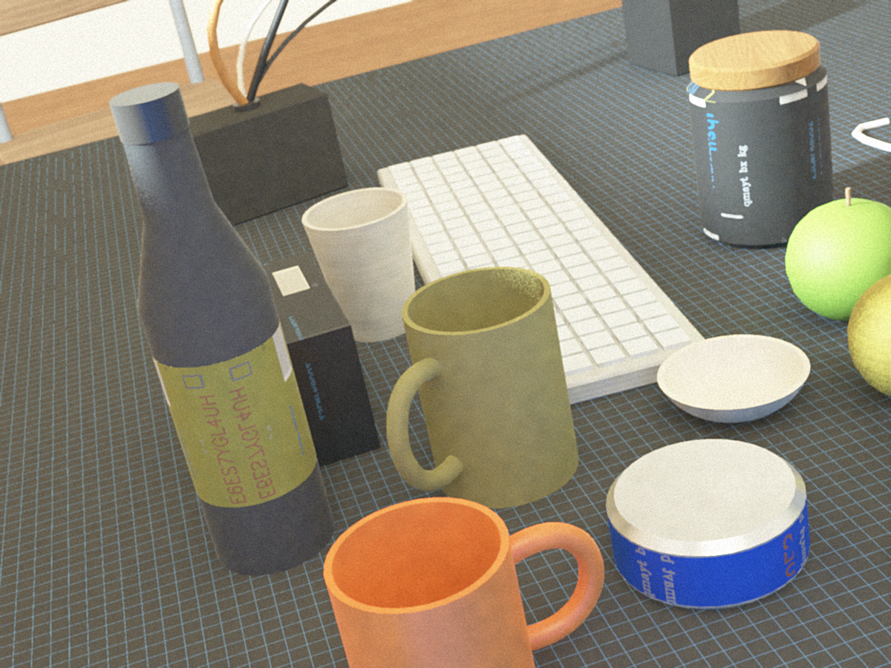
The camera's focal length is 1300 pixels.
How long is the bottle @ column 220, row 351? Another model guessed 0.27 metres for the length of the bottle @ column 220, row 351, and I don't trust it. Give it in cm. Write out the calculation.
Distance from the camera ≈ 58.7 cm
Endpoints: (140, 87), (285, 570)
Size in pixels = √((285 − 140)² + (570 − 87)²) = 504 px
Real size = distance from the camera × size in pixels ÷ focal length = 58.7 × 504 ÷ 1300 = 22.8 cm
